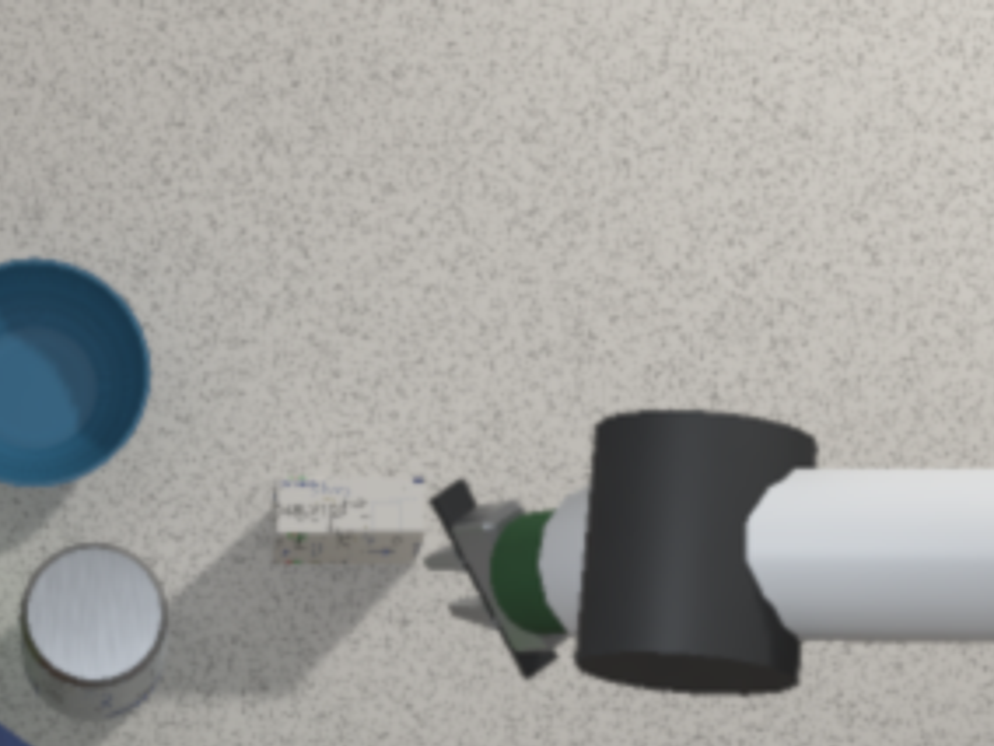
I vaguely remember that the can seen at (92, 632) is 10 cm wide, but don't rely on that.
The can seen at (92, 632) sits 285 cm from the camera.
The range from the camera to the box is 289 cm.
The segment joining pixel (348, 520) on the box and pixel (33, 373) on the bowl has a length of 20 cm.
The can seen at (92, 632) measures 7 cm across.
